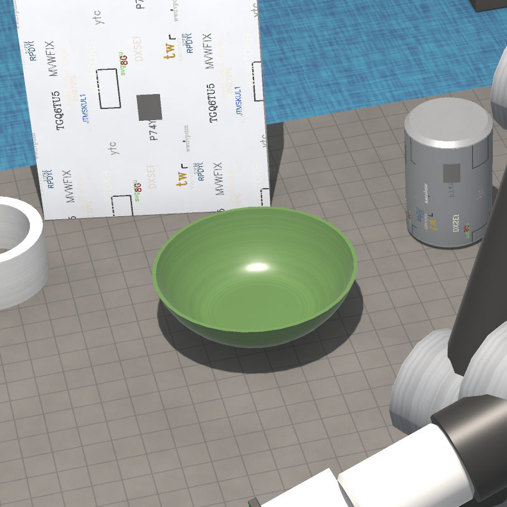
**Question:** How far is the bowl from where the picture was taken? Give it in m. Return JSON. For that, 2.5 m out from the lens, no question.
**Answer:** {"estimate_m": 2.5}

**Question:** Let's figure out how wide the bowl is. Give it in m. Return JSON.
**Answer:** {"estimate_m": 0.23}

